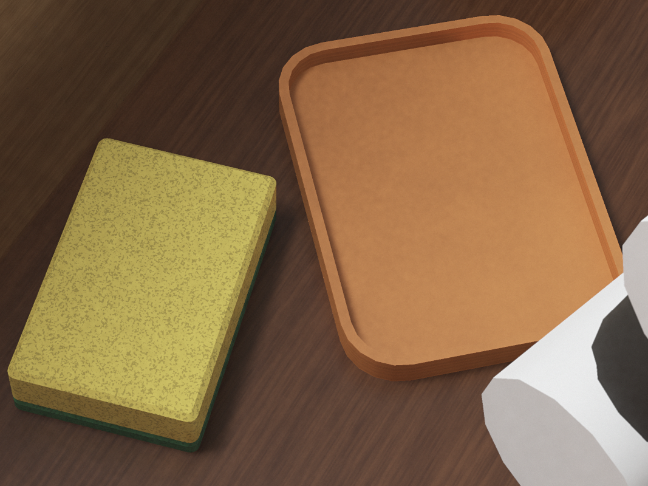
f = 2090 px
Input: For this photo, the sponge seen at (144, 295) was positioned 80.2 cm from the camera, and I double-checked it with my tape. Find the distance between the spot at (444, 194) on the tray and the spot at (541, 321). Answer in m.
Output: 0.07 meters.
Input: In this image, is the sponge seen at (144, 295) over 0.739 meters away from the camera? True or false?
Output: True.
